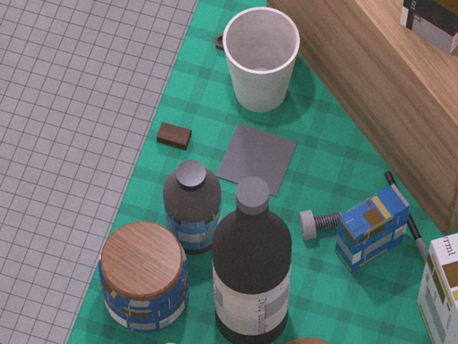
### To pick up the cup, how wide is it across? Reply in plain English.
The cup has a width of 0.07 m.

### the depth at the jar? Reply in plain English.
Seen from the camera, the jar lies at a depth of 1.78 m.

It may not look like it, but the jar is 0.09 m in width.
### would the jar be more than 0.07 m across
Yes.

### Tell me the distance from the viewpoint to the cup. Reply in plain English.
The range from the camera to the cup is 2.02 m.

